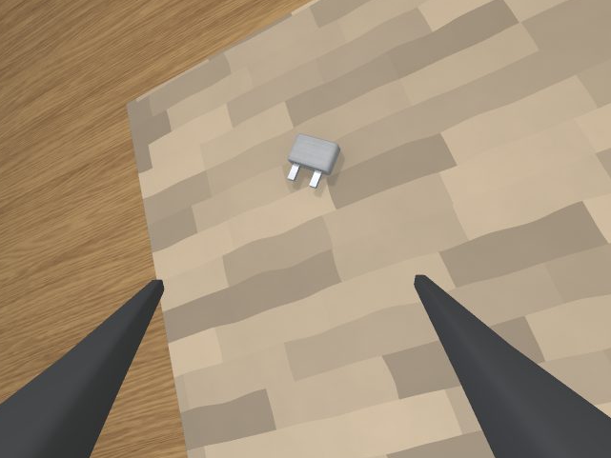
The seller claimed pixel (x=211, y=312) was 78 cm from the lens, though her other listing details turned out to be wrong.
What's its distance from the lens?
31 cm.
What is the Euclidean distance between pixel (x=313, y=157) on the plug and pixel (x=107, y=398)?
23 cm.
